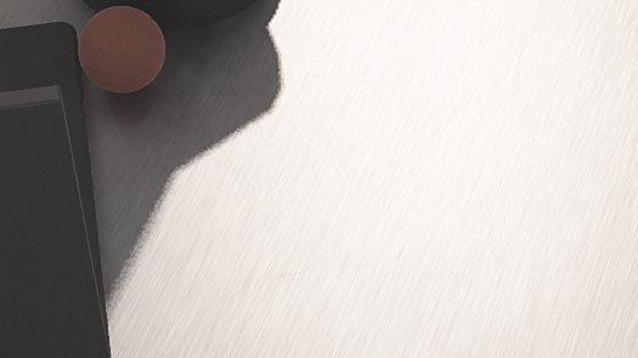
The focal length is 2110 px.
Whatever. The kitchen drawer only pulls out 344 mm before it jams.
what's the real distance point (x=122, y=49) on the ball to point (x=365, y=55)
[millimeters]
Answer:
about 126 mm
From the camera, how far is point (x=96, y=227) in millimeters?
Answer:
about 978 mm
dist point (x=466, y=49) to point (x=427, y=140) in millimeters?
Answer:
about 64 mm
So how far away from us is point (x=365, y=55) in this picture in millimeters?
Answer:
about 1059 mm
